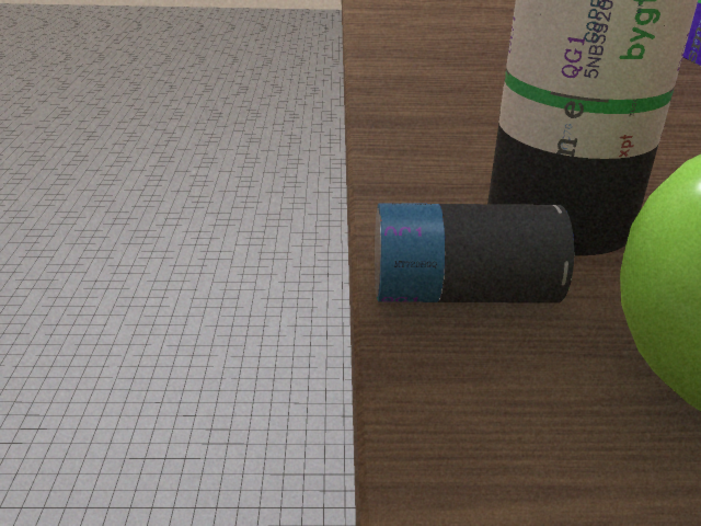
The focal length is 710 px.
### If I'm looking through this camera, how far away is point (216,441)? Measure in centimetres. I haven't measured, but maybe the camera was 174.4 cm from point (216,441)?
139 cm.

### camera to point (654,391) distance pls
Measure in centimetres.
20.5 cm.

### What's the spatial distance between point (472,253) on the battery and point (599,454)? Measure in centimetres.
6.9 cm.

